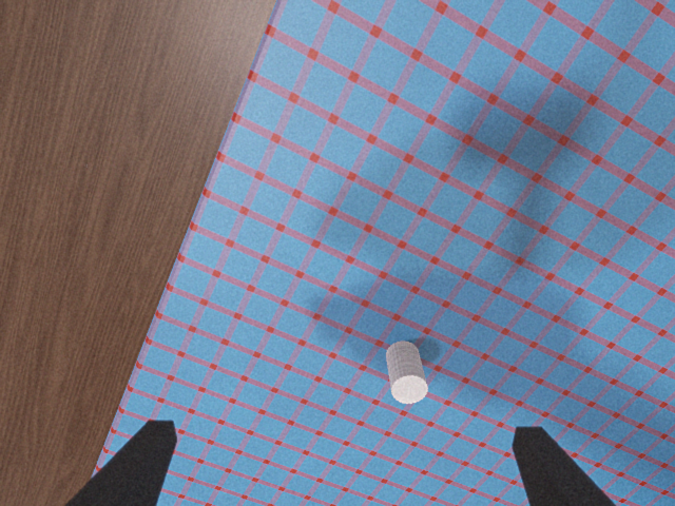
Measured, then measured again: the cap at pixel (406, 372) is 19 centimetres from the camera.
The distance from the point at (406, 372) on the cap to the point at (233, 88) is 74.8 centimetres.
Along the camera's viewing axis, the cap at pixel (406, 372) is 19 centimetres out.
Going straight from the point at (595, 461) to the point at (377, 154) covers 21.7 centimetres.
